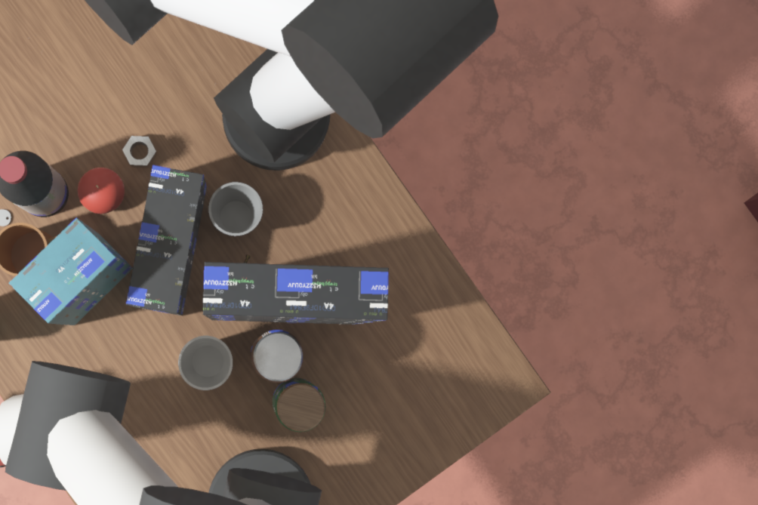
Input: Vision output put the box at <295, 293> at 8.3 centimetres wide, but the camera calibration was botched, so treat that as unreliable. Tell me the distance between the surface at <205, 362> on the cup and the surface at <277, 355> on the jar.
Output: 17.1 centimetres
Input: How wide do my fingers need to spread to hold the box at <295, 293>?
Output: 6 centimetres
